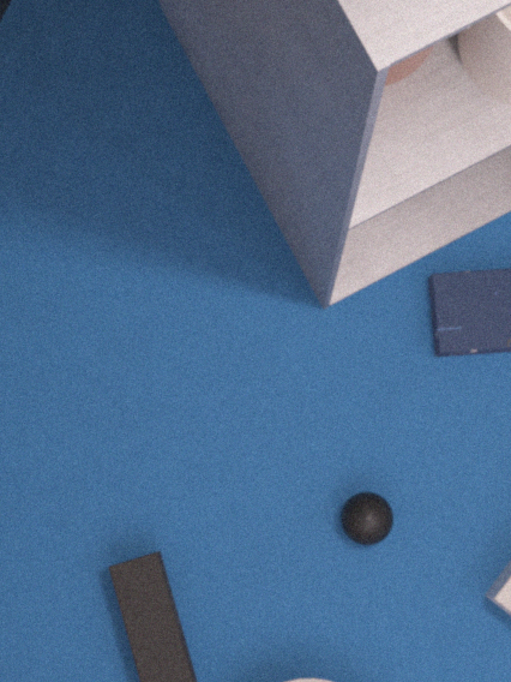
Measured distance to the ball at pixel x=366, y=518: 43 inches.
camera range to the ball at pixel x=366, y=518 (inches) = 43
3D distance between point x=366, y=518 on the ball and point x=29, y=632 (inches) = 11.5
